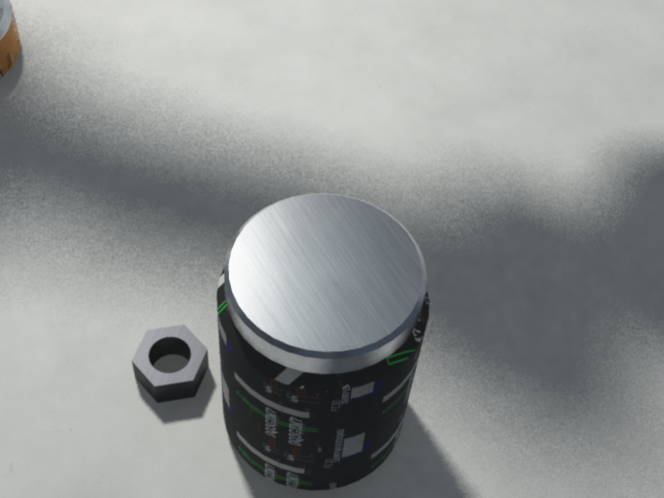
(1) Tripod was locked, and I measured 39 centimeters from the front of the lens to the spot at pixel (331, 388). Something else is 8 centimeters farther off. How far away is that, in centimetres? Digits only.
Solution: 47
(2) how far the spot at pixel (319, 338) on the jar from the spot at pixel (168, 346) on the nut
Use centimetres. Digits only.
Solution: 14.4
